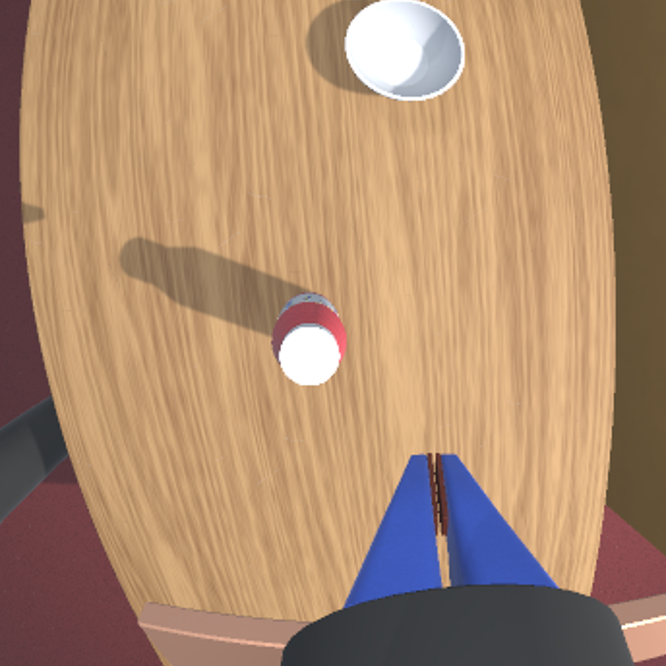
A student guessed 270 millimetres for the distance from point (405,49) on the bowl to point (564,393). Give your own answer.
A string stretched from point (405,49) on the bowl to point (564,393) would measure 337 millimetres.
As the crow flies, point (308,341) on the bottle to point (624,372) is 826 millimetres.
